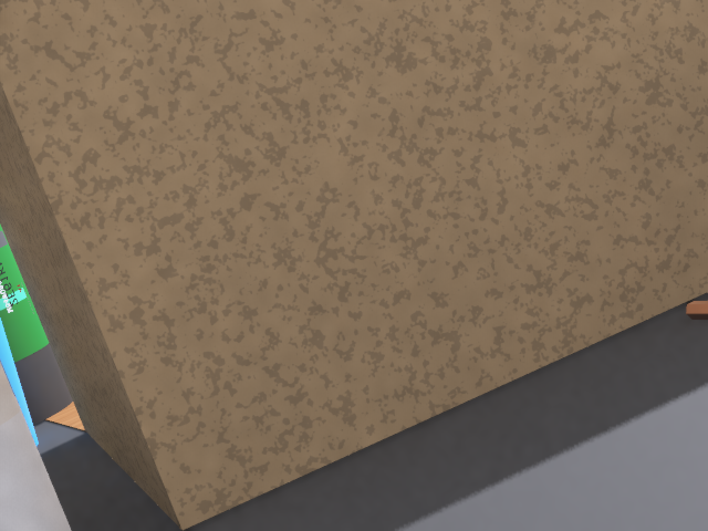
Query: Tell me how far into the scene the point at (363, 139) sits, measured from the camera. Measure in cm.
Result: 63.2
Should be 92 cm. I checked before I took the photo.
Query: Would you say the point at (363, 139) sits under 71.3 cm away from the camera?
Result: no
